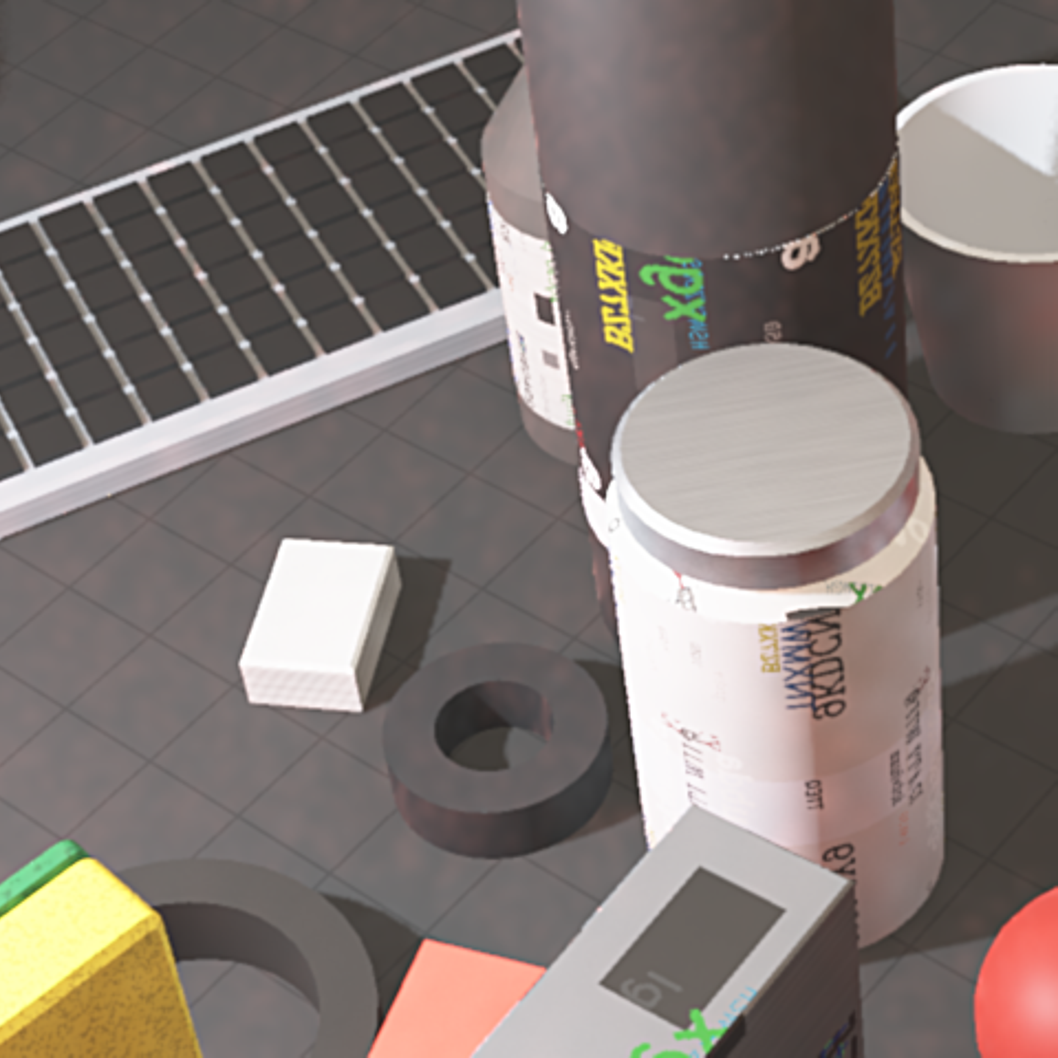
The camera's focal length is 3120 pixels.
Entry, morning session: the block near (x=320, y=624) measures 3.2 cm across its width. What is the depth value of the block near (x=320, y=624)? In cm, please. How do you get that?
True size ≈ 3.2 cm (your figure)
Endpoints: (263, 606), (383, 643)
Size in pixels = √((383 - 263)² + (643 - 606)²) = 126 px
Depth = focal length × true size / size in pixels = 3120 × 3.2 / 126 = 79.2 cm
